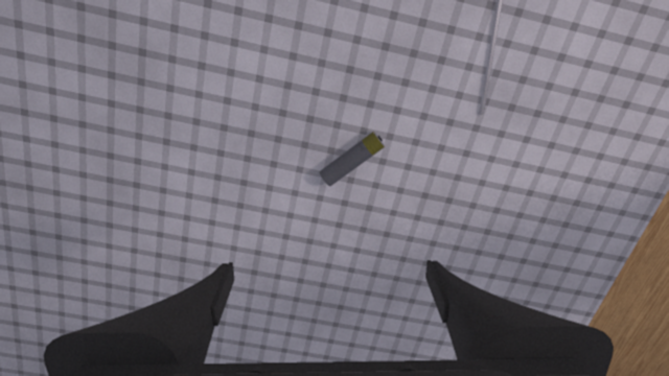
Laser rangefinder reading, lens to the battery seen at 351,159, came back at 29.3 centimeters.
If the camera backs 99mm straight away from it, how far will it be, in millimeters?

392mm

